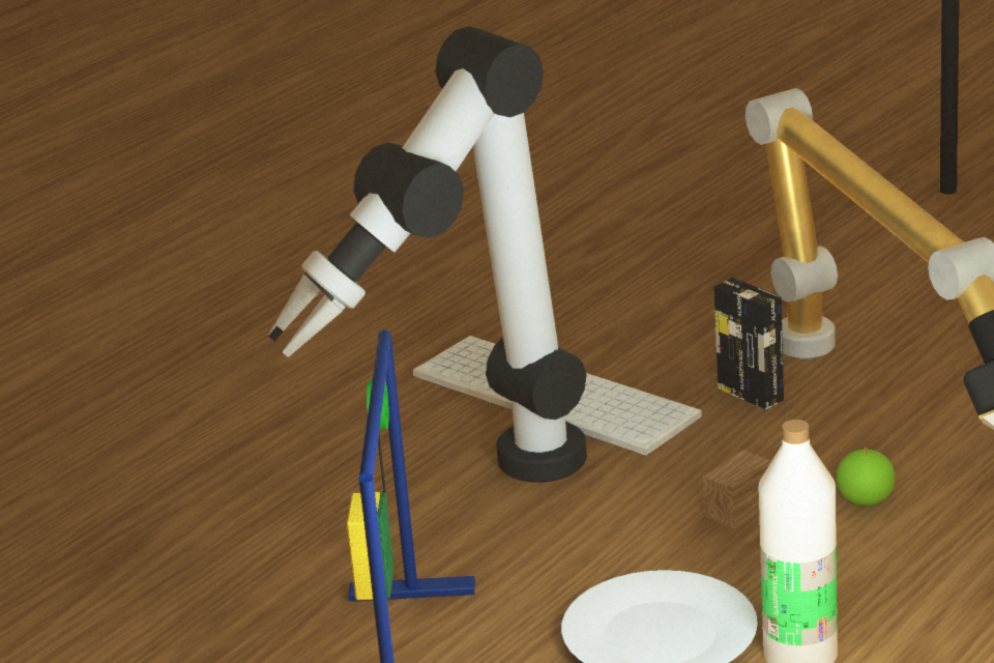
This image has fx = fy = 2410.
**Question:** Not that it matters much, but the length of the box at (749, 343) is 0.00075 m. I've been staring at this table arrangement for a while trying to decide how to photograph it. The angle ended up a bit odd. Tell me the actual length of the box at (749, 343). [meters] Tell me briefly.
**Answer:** About 0.17 m, going by the photo. Is 0.00075 m a typo?

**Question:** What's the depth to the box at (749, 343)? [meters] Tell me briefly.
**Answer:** Looks like 3.4 m.

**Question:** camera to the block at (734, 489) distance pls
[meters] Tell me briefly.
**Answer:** Depth: 3.12 m.

